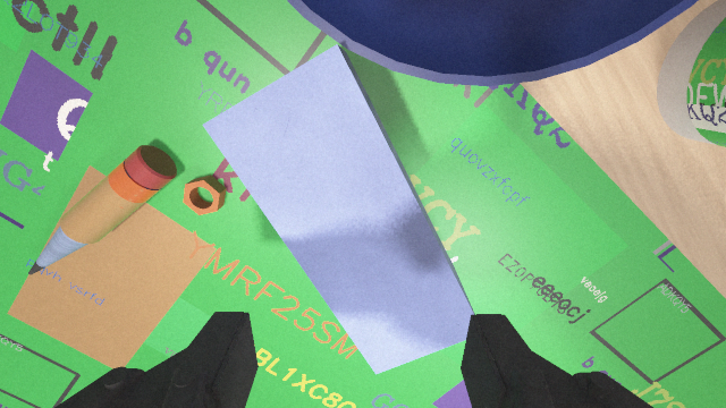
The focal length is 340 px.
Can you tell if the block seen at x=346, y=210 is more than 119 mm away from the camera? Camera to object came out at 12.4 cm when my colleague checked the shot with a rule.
yep
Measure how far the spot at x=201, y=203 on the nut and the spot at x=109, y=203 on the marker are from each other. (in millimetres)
around 39 mm
